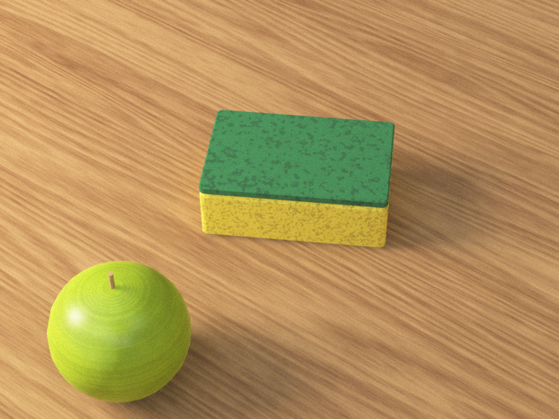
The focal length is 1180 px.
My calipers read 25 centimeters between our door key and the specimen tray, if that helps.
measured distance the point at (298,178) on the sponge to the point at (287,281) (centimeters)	6
